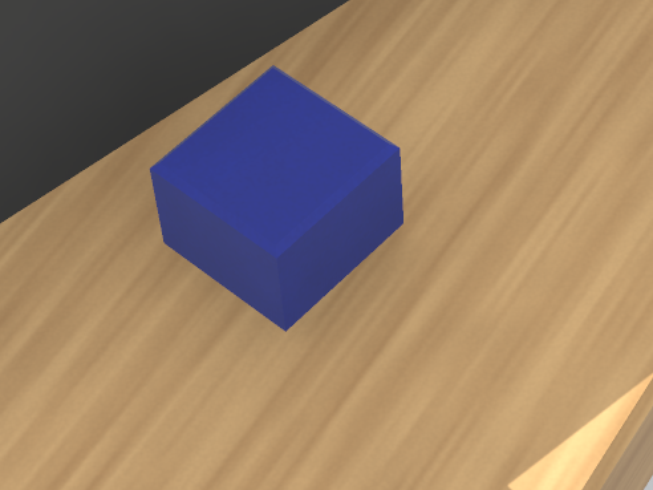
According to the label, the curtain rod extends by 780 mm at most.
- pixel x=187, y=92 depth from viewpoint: 391 mm.
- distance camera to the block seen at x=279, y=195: 350 mm.
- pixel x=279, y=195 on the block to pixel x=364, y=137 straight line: 18 mm.
